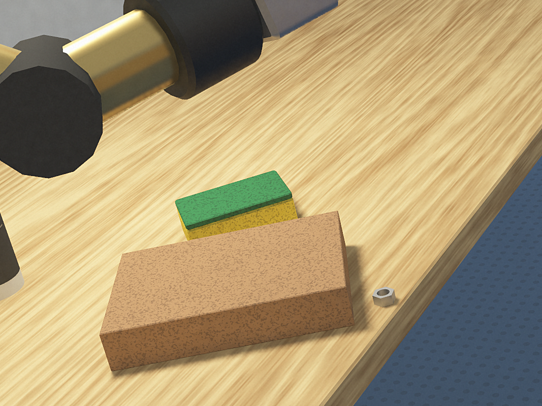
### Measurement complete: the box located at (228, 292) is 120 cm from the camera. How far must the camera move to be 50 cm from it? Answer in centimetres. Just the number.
70

